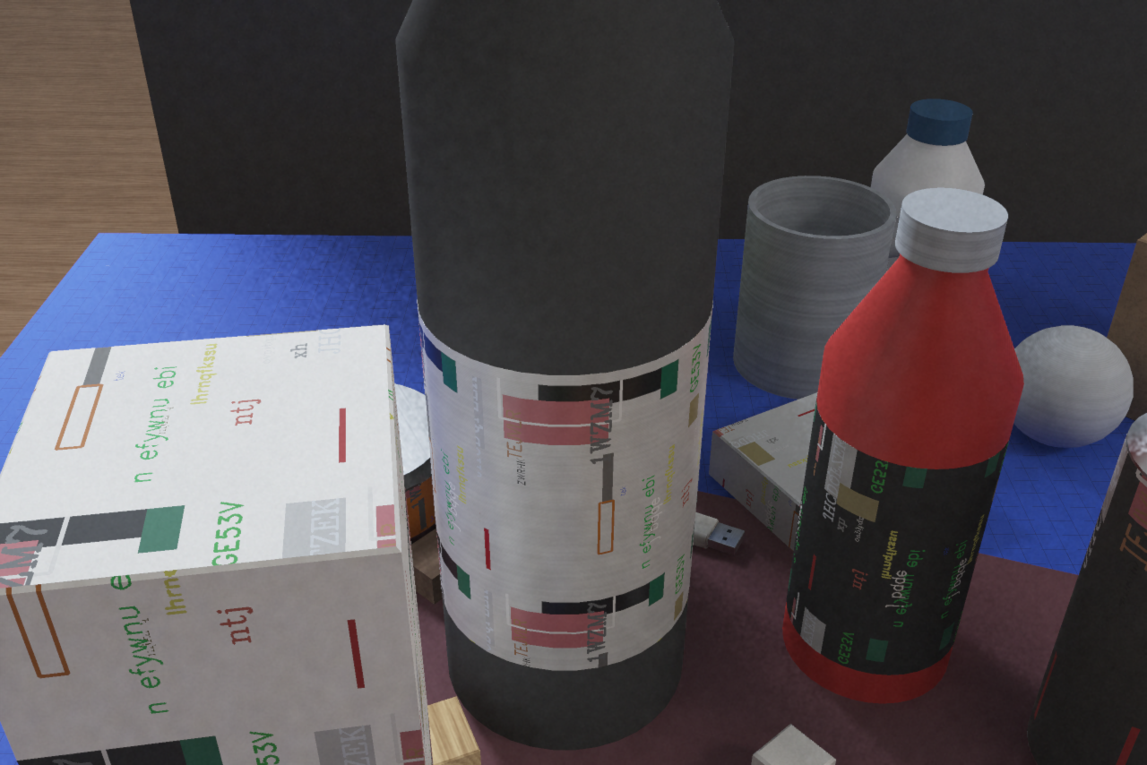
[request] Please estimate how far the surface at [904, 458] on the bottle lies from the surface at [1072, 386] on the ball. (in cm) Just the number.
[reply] 20
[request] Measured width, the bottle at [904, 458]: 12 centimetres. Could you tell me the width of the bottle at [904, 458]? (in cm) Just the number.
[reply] 12
